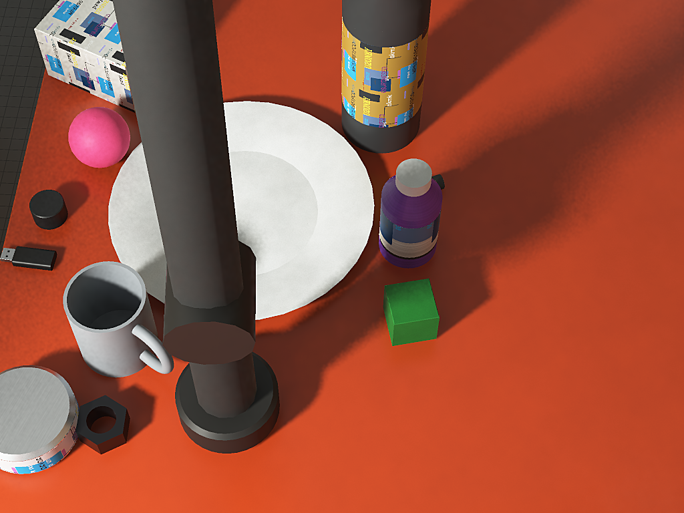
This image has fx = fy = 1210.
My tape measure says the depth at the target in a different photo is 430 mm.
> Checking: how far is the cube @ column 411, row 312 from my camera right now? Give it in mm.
1023 mm
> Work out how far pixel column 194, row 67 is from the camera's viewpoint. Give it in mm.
620 mm
